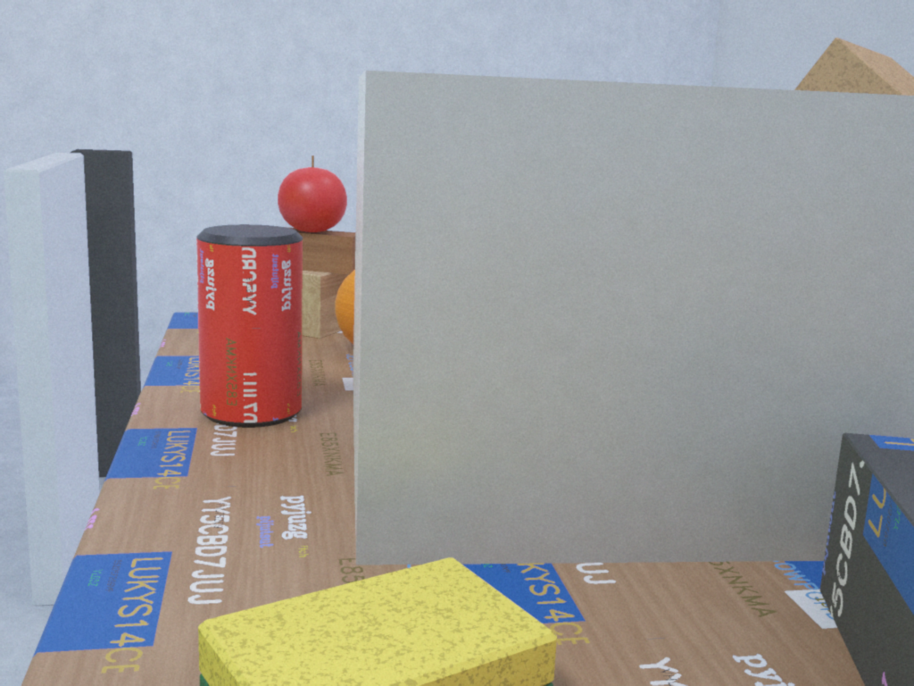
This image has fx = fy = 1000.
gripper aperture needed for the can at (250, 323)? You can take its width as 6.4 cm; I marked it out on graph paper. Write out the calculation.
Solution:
Actual span = 6.4 cm (your figure)
So the width is 6.4 cm.
